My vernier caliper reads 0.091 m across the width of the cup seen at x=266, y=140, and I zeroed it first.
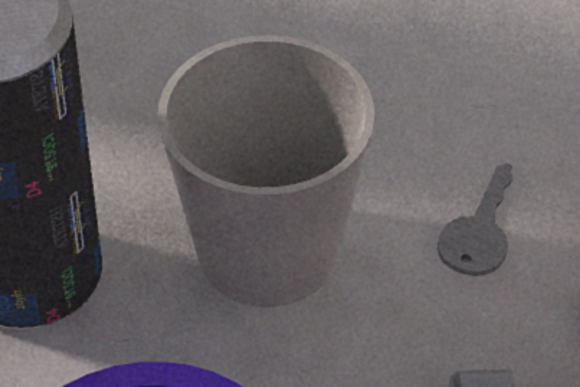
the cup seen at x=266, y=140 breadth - 0.091 m
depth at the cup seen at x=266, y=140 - 0.904 m
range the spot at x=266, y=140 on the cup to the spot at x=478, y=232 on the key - 0.115 m
